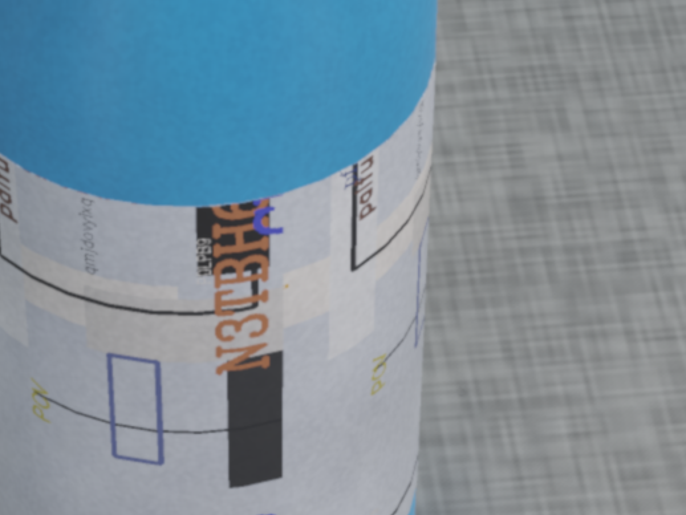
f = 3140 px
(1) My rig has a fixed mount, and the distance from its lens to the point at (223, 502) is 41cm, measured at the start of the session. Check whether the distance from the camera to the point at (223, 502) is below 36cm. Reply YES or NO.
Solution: NO
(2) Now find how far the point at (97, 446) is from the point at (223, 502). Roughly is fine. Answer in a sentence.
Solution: It comes to 2cm.
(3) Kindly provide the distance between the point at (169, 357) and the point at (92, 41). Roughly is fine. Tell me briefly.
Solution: 5cm
